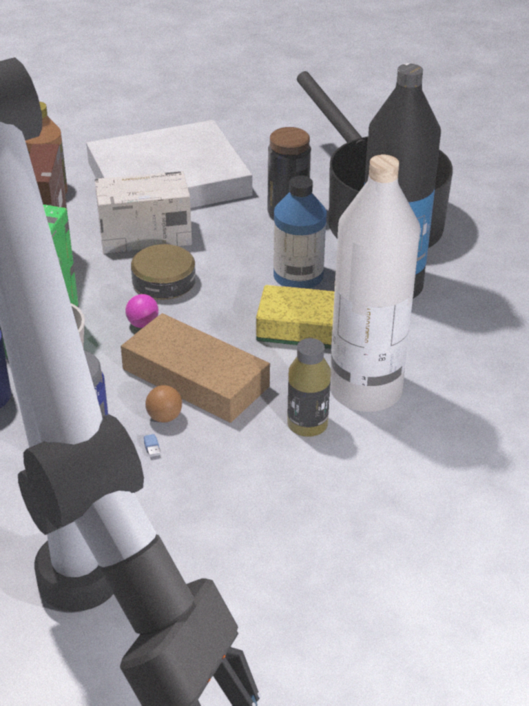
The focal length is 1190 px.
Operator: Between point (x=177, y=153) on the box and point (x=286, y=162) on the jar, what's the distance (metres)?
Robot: around 0.22 m
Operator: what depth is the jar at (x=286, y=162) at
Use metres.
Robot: around 1.64 m
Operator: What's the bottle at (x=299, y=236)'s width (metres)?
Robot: around 0.07 m
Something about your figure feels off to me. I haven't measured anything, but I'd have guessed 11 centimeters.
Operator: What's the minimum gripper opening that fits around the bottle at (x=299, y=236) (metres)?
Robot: around 0.07 m
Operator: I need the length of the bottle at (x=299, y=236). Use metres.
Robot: around 0.15 m
